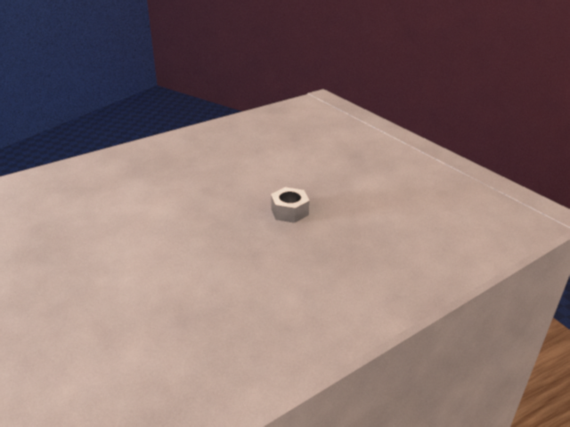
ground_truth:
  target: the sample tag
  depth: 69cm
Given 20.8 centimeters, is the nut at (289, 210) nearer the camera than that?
No
